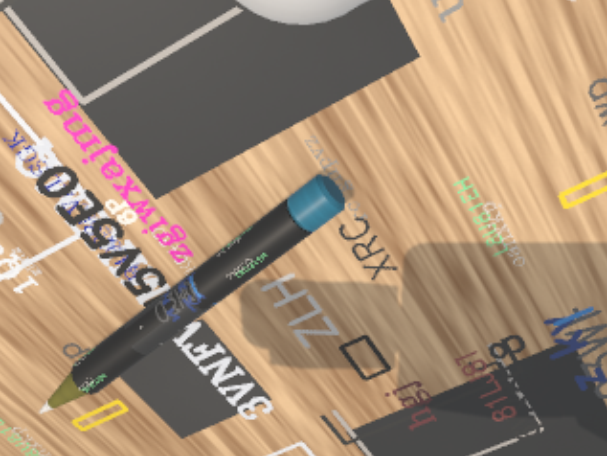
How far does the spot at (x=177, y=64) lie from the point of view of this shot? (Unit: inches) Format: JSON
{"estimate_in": 5.9}

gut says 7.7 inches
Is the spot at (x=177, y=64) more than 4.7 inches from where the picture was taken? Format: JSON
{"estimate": true}

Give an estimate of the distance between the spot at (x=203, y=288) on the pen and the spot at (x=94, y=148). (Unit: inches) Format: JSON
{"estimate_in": 1.6}

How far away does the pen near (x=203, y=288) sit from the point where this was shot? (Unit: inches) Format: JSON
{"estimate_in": 6.7}

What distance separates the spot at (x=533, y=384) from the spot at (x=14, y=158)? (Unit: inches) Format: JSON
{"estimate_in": 5.9}

